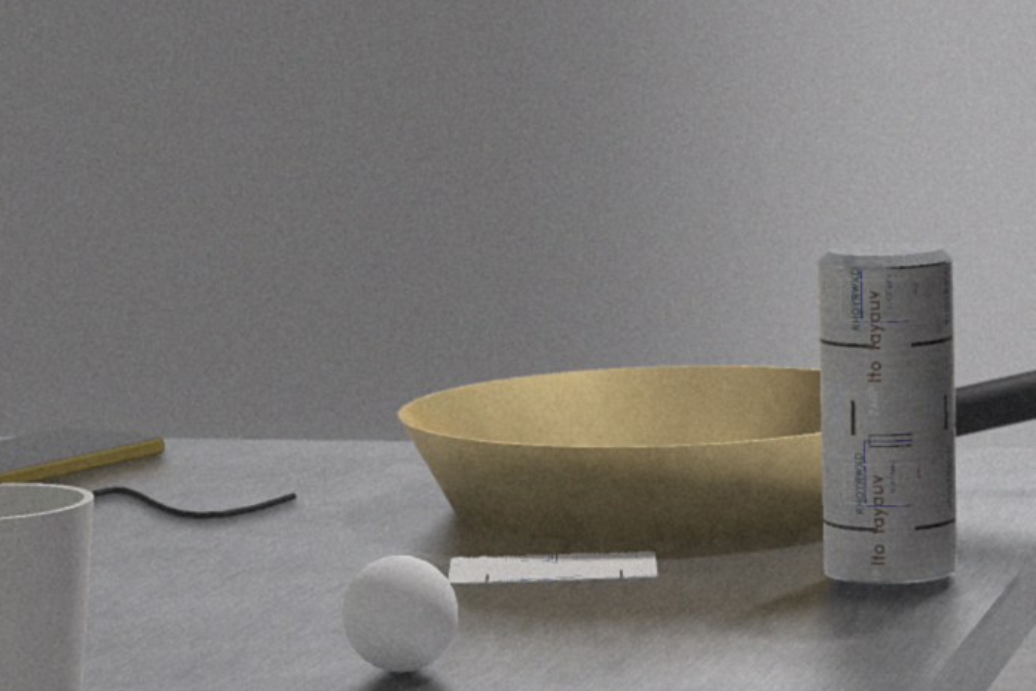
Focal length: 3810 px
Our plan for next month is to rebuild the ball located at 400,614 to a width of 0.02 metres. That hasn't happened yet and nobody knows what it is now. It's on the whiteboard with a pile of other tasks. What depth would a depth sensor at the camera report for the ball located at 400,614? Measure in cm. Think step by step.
Real size ≈ 4.2 cm
Endpoints: (342, 613), (457, 613)
Apparent size = 457 - 342 = 115 px
Depth = focal length · real size / apparent size = 3810 · 4.2 / 115 = 139.1 cm
